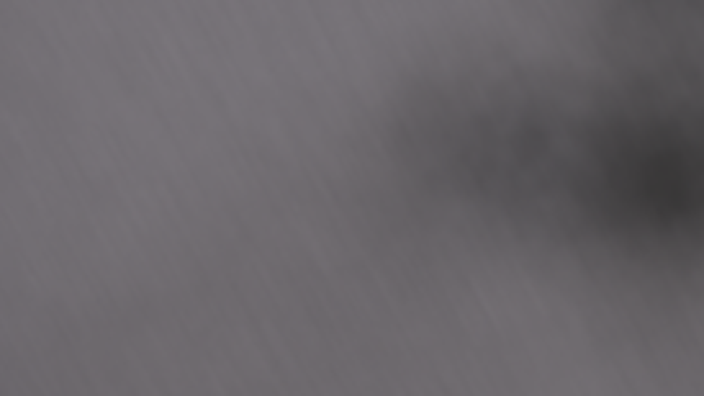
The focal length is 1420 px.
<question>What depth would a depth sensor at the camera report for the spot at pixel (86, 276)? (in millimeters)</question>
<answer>About 274 mm.</answer>
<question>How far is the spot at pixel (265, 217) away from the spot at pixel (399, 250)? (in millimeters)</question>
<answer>About 25 mm.</answer>
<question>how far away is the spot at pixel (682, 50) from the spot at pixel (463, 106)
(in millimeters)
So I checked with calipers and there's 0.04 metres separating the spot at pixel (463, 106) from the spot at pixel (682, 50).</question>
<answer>40 mm.</answer>
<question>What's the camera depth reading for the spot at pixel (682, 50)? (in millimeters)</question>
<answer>About 242 mm.</answer>
